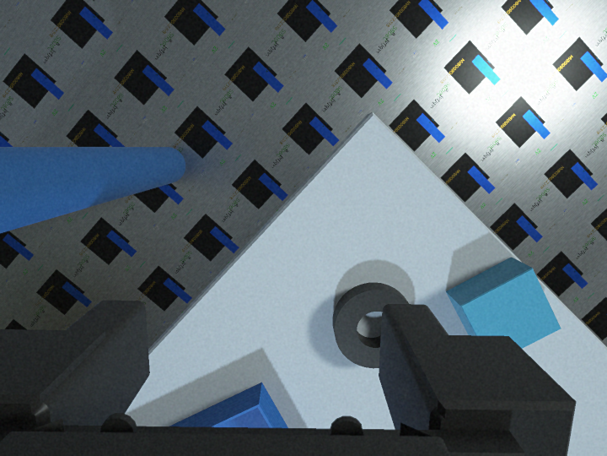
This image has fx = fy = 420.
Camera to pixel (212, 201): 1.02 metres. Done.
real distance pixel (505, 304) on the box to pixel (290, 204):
0.18 metres
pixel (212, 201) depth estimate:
1.02 metres
